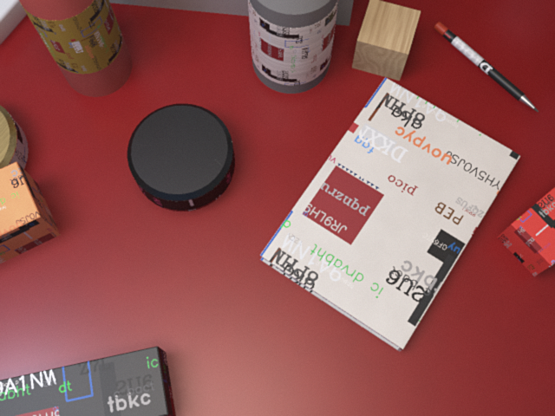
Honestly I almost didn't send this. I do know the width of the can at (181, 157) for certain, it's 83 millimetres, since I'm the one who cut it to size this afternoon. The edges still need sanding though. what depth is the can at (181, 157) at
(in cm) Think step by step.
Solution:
Actual span ≈ 8.3 cm (your figure)
Edges: (135, 180), (229, 133)
Span in the image = √((229 − 135)² + (180 − 133)²) = 105 px
Focal length ≈ 680 px
Depth = focal length × actual span ÷ span in the image = 680 × 8.3 ÷ 105 = 53.8 cm
